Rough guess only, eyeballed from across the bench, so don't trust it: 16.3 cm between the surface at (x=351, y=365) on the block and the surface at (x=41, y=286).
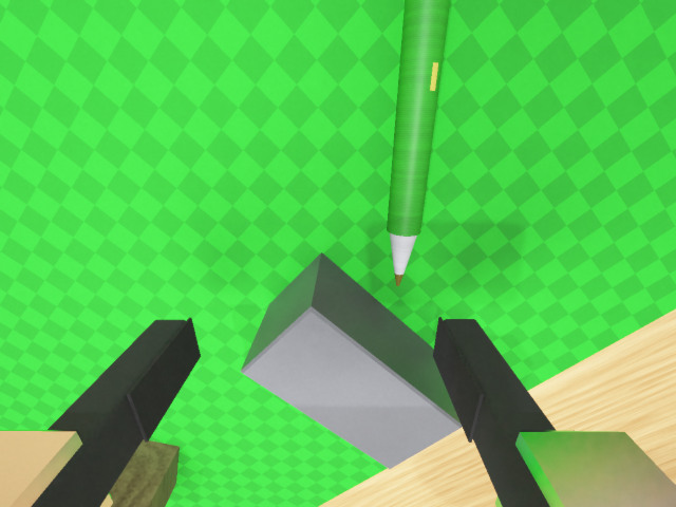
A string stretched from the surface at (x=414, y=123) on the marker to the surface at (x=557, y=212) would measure 8.3 cm.
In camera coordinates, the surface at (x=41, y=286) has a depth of 15.6 cm.
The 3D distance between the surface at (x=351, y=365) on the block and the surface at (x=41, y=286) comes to 17.4 cm.
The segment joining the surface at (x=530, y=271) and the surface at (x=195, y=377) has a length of 20.1 cm.
